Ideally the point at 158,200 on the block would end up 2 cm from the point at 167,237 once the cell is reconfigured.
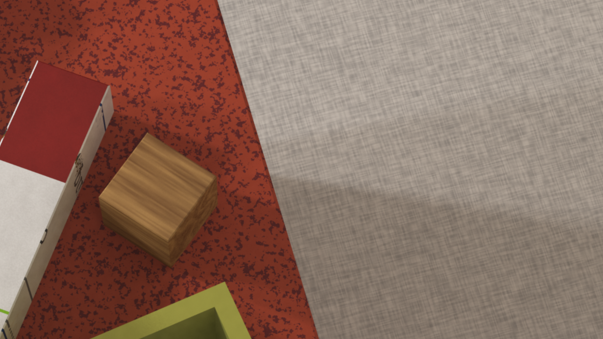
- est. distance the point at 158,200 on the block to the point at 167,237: 2.1 cm
